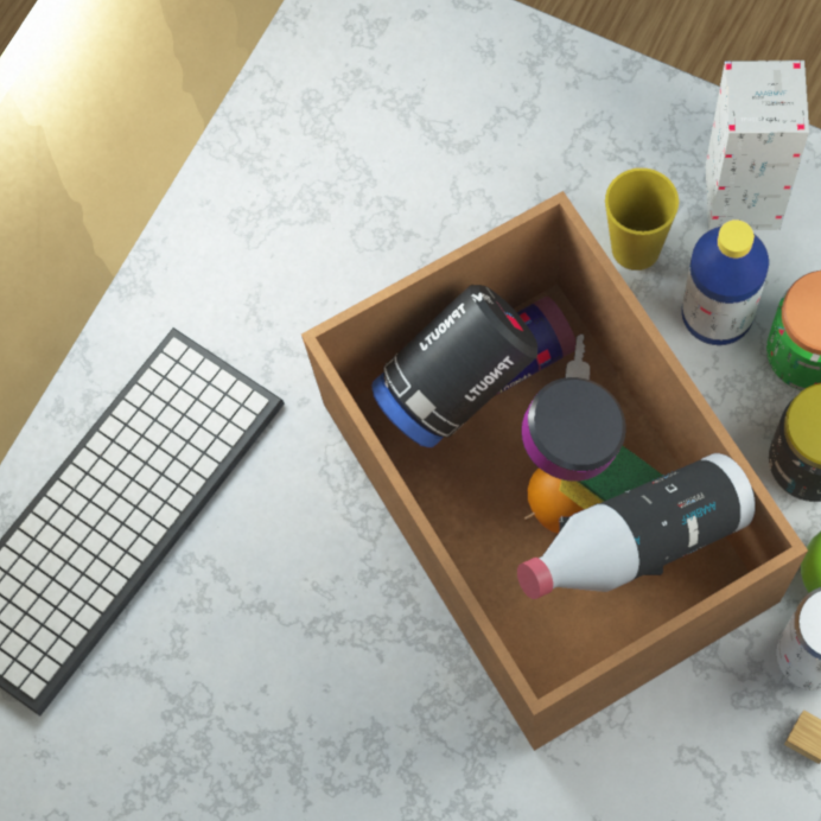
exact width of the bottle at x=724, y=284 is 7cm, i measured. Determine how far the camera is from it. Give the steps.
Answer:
Physical span ≈ 7.0 cm (given)
Edges: (689, 275), (762, 290)
Span in pixels = √((762 - 689)² + (290 - 275)²) = 75 px
Focal length ≈ 1760 px
Depth = focal length × physical span / span in pixels = 1760 × 7.0 / 75 = 164.3 cm
